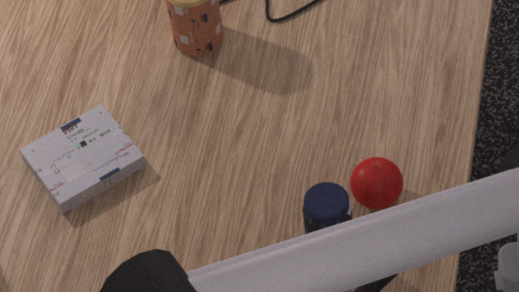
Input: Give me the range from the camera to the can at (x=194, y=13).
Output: 2.01 meters.
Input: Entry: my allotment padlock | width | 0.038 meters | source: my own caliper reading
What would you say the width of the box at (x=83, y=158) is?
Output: 0.14 meters.
